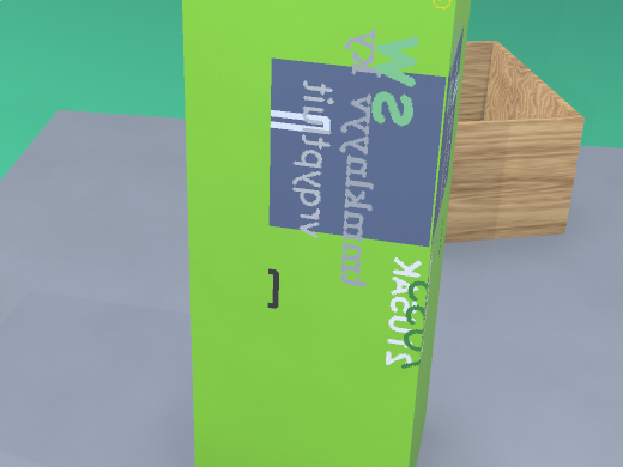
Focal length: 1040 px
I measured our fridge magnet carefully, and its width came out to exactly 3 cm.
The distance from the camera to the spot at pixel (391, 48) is 27 cm.
